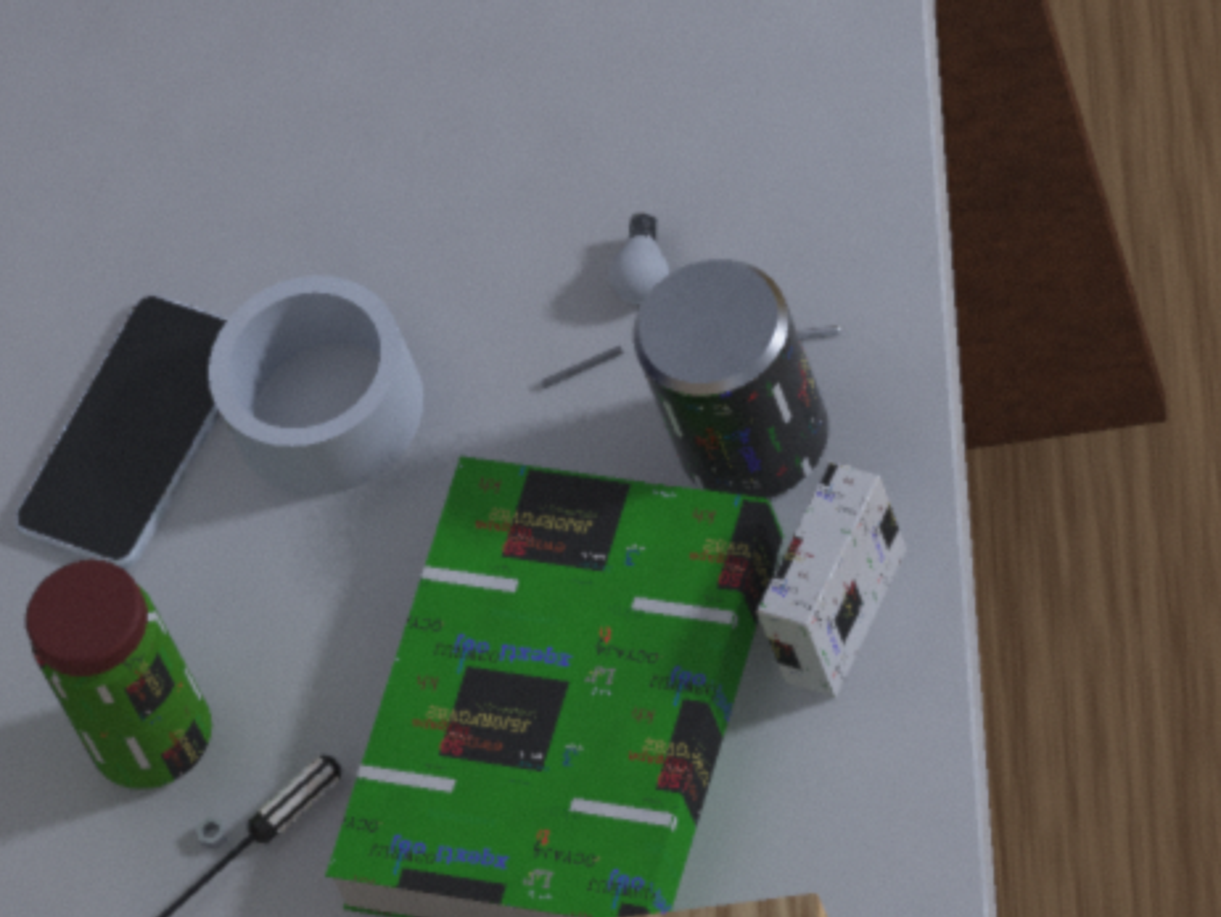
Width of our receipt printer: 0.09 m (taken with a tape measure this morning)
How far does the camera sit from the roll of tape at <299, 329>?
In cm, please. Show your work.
Actual span ≈ 9.4 cm
Opposite edges: (228, 429), (403, 341)
Span in the image = √((403 - 228)² + (429 - 341)²) = 196 px
Focal length ≈ 7920 px
Distance from the camera = focal length · actual span / span in the image = 7920 · 9.4 / 196 = 379.8 cm
